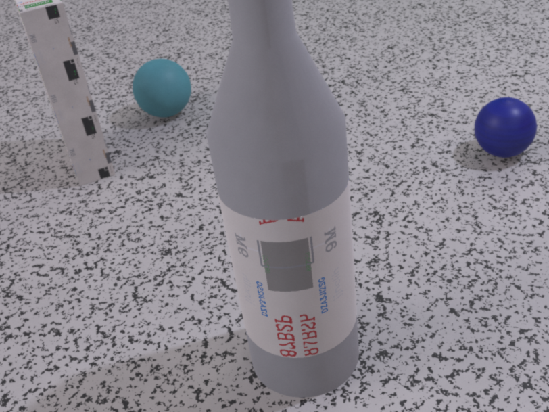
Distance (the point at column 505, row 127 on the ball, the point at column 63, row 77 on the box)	40.8 centimetres
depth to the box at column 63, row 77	61.7 centimetres
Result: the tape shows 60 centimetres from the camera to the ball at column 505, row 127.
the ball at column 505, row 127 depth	60 centimetres
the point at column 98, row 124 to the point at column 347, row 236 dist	35.6 centimetres
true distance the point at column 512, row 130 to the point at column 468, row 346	23.1 centimetres
